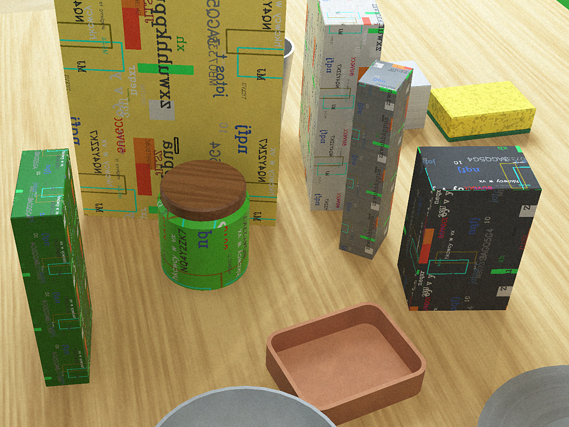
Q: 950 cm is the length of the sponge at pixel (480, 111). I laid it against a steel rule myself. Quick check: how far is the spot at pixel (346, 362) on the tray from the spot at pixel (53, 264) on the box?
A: 28 cm
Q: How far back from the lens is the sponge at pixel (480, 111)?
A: 100.8 cm
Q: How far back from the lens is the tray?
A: 73.2 cm
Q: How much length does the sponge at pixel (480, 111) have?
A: It looks closer to 12.8 cm, so I'd double-check that 950 cm.
